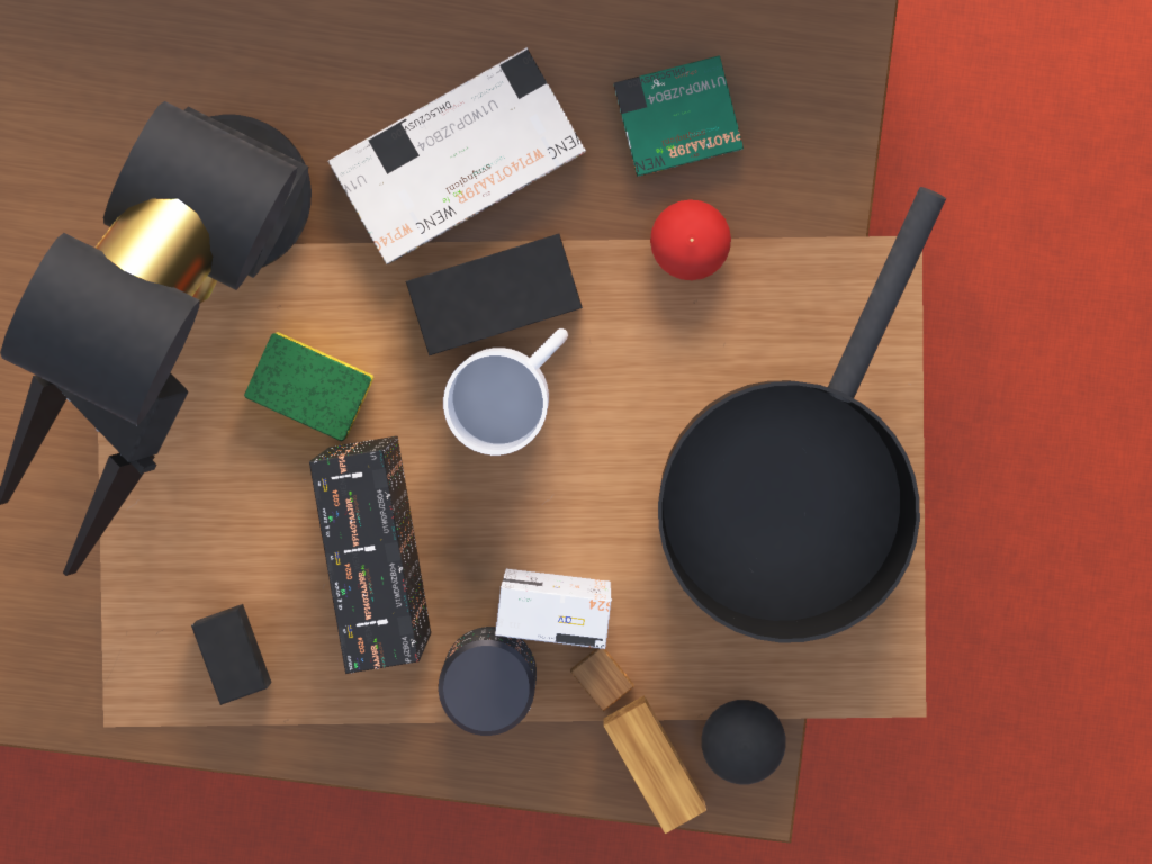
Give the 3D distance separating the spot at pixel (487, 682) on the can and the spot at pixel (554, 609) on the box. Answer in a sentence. The distance is about 0.3 feet.
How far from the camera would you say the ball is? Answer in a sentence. The camera is 9.5 feet from the ball.
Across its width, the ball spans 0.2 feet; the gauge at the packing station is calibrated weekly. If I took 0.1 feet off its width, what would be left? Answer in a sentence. It works out to 0.1 feet.
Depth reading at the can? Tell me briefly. 8.6 feet.
